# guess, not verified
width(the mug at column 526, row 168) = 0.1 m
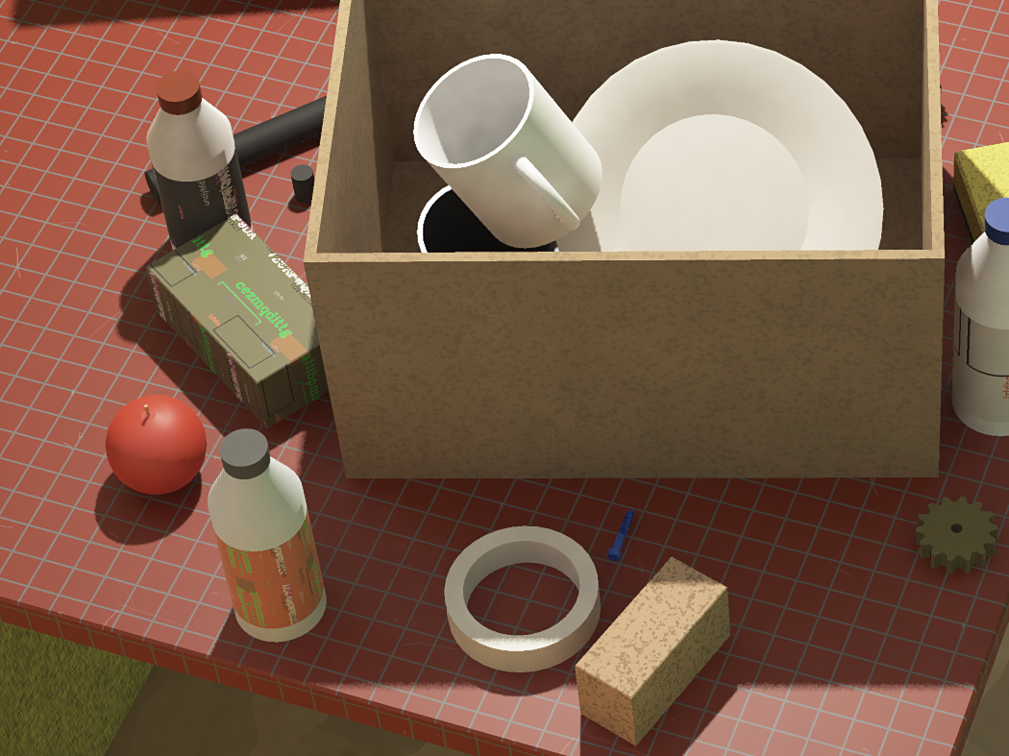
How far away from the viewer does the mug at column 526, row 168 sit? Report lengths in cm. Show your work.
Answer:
Physical size ≈ 8.6 cm
Opposite edges: (458, 194), (561, 109)
Size in the image = √((561 - 458)² + (194 - 109)²) = 134 px
Focal length ≈ 3260 px
Depth = focal length × physical size / size in the image = 3260 × 8.6 / 134 = 209.2 cm
